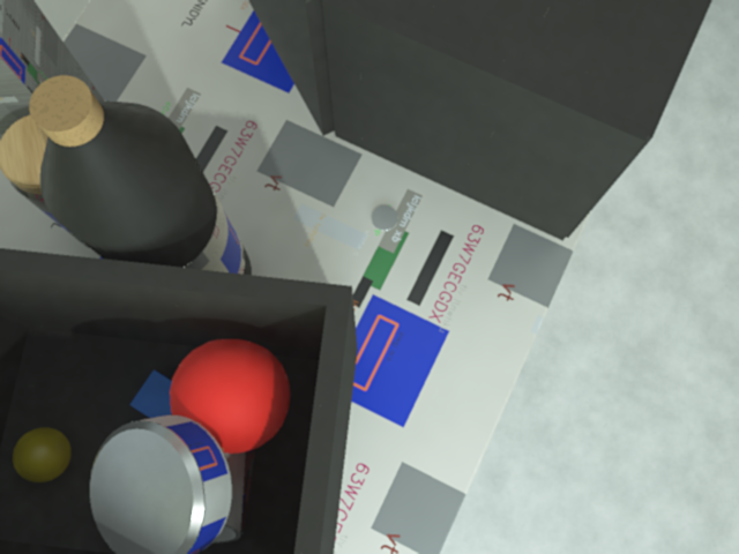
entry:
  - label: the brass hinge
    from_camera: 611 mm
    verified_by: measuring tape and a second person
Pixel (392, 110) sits 585 mm from the camera.
